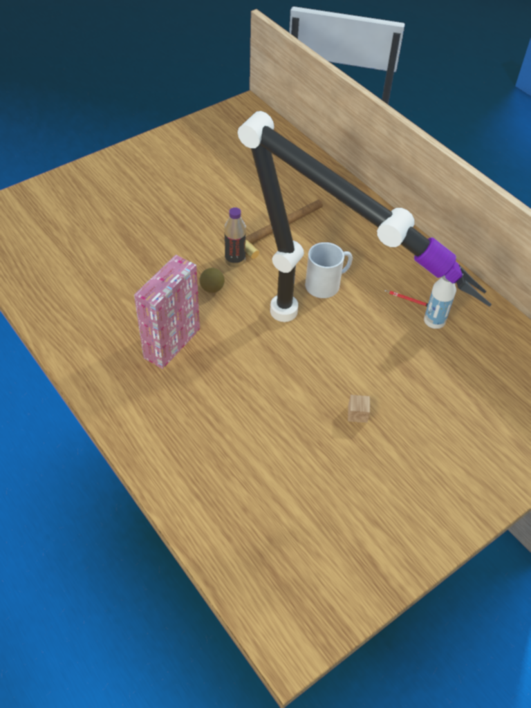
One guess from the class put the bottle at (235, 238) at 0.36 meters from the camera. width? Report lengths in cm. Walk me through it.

Depth ≈ 199.6 cm
Edges: (225, 237), (245, 237)
Span in the image = 245 - 225 = 20 px
Focal length ≈ 780 px
True span = depth × span in the image / focal length = 199.6 × 20 / 780 = 5.1 cm
